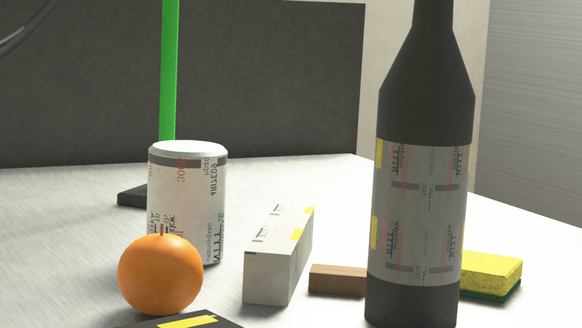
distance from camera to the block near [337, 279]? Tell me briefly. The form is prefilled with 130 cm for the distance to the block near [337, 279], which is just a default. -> Maybe 89.2 cm.
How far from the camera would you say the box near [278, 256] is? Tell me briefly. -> Roughly 84.7 cm.
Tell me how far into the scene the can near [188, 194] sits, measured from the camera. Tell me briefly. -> Maybe 93.2 cm.
